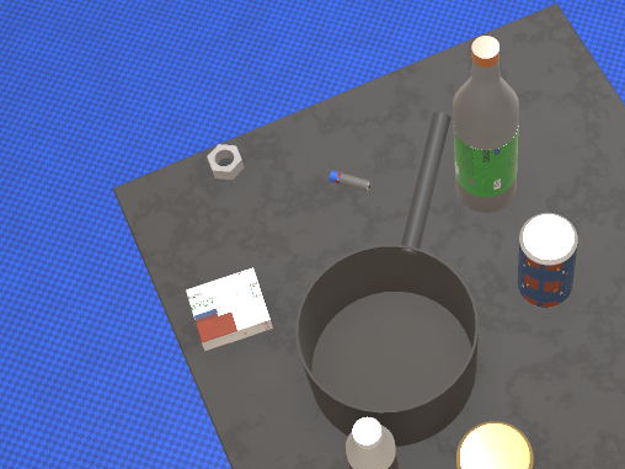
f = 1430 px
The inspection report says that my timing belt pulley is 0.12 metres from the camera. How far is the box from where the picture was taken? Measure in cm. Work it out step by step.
Actual size ≈ 8.2 cm
Opposite edges: (194, 320), (262, 298)
Size in the image = √((262 - 194)² + (320 - 298)²) = 71 px
Distance from the camera = focal length · actual size / size in the image = 1430 · 8.2 / 71 = 165.2 cm
